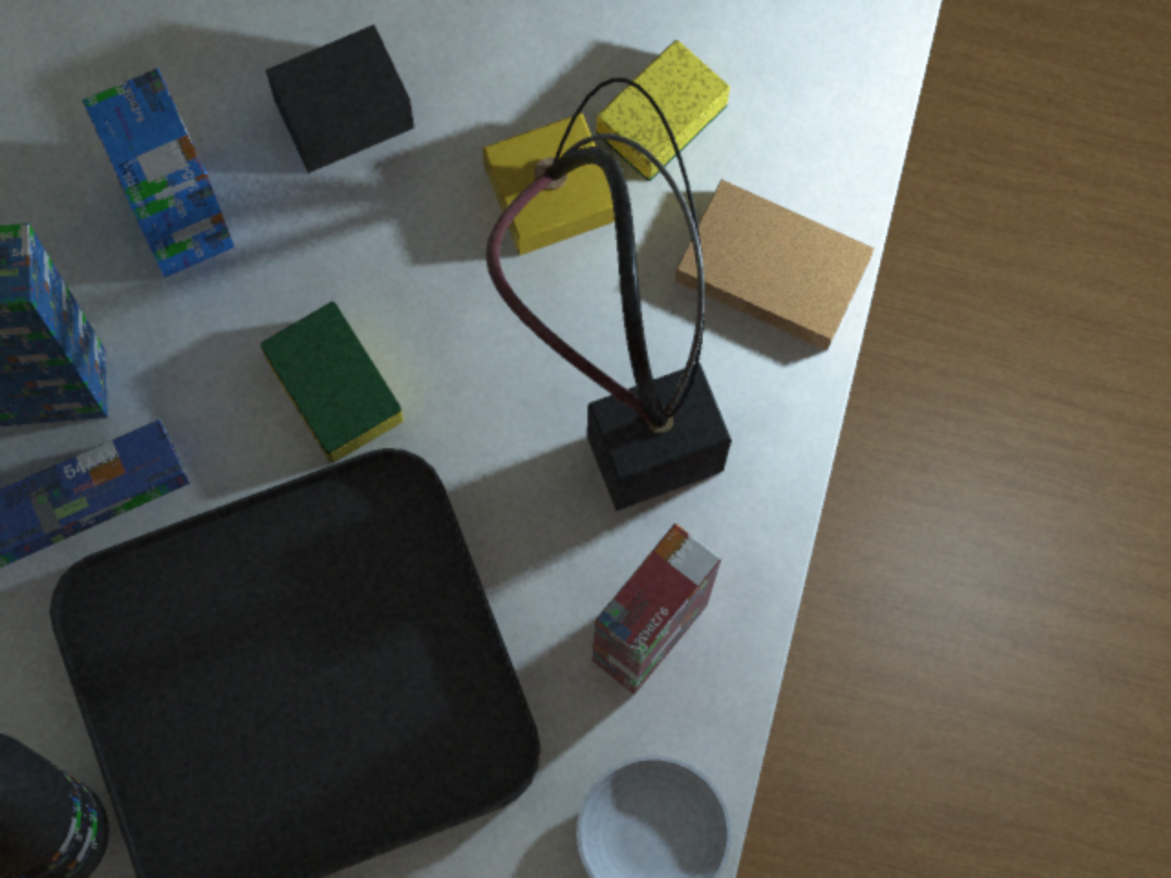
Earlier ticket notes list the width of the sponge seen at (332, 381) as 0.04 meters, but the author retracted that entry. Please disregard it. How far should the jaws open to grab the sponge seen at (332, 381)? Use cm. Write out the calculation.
Depth ≈ 193.6 cm
Opposite edges: (295, 404), (369, 359)
Apparent span = √((369 - 295)² + (404 - 359)²) = 87 px
Focal length ≈ 2530 px
Physical span = depth · apparent span / focal length = 193.6 · 87 / 2530 = 6.7 cm
